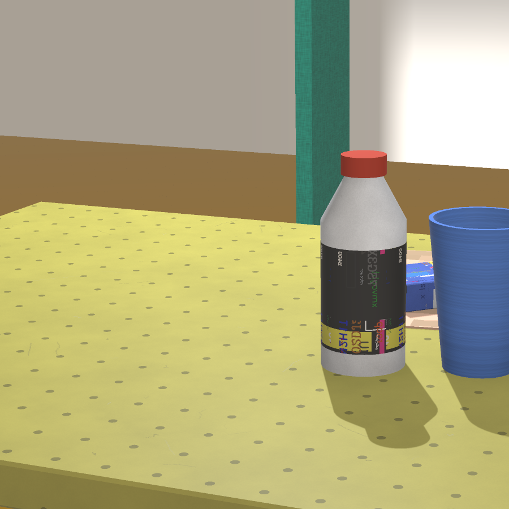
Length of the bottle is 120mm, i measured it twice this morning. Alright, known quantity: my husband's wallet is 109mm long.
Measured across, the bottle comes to 45mm.
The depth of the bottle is 741mm.
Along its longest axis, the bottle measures 120mm.
